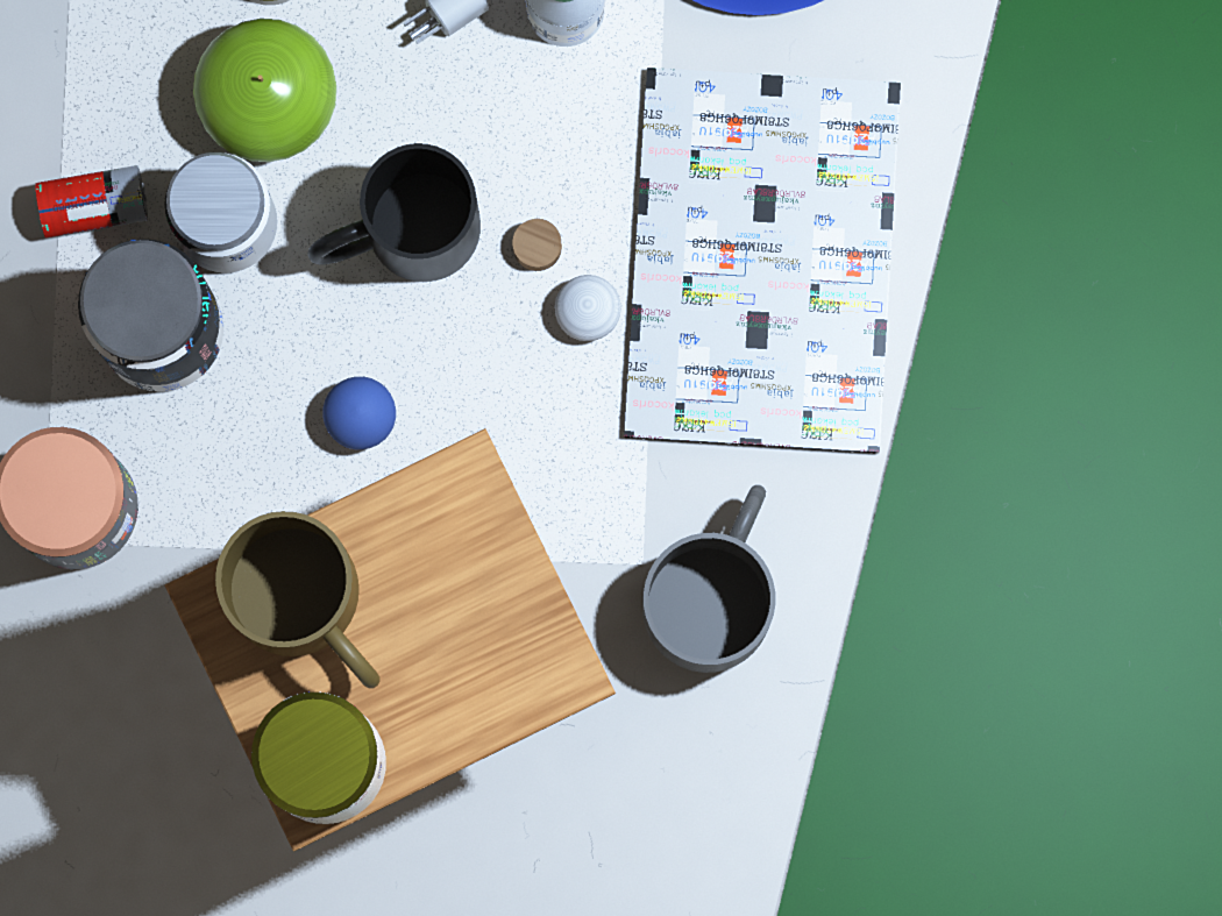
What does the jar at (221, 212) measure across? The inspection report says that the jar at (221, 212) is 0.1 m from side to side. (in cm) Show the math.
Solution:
True size = 10.0 cm (from the question)
Answer: 10.0 cm
